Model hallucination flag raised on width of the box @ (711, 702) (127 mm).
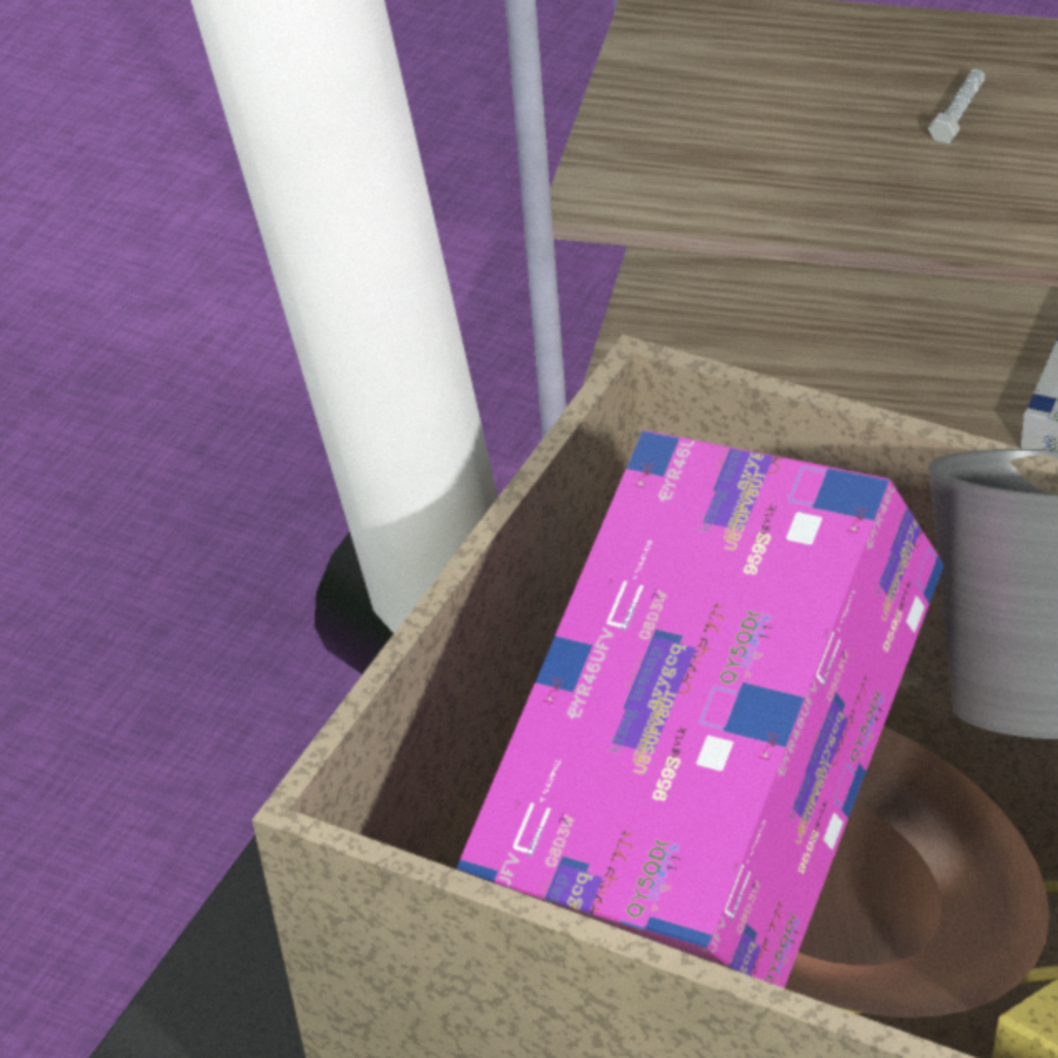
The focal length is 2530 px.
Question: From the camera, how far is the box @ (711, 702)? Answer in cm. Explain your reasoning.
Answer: Real span ≈ 10.9 cm
Opposite edges: (557, 630), (873, 750)
Span in the image = √((873 - 557)² + (750 - 630)²) = 338 px
Distance from the camera = focal length × real span / span in the image = 2530 × 10.9 / 338 = 81.6 cm
